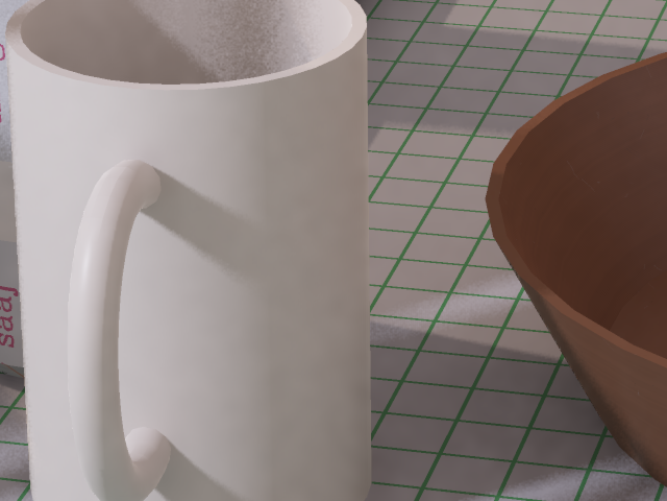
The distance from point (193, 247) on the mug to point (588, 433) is 4.8 inches.
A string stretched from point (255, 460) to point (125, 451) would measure 1.7 inches.
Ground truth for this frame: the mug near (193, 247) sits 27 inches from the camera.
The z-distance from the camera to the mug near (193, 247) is 27 inches.
